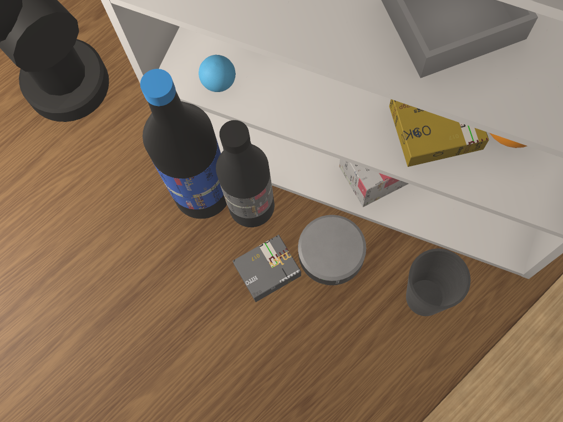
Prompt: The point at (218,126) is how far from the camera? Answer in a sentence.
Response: The camera sees the point at (218,126) at a depth of 98.5 centimetres.

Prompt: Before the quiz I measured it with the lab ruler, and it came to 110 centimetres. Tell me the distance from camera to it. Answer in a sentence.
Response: The depth of the point at (218,126) is 110 centimetres.

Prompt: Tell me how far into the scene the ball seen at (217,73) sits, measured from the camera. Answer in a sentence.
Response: The distance between the lens and the ball seen at (217,73) is 86.5 centimetres.

